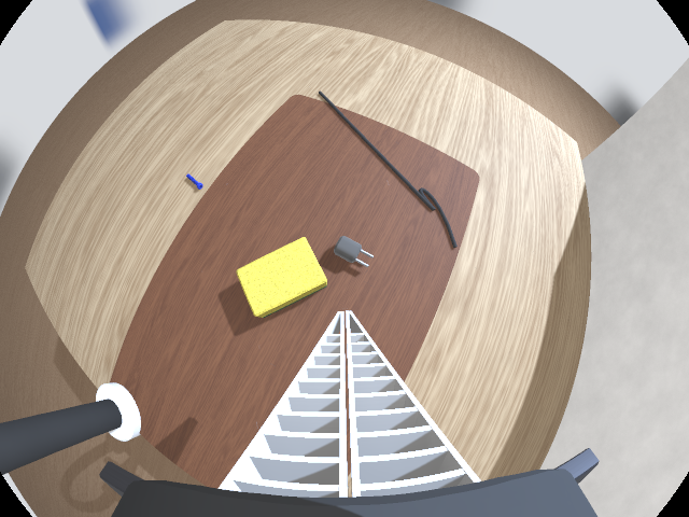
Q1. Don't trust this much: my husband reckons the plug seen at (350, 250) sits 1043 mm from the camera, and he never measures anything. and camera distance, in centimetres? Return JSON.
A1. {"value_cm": 28.4}

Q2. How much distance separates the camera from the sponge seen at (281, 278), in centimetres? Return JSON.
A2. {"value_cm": 25.9}

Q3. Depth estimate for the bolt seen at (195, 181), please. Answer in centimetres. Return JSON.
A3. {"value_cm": 31.6}

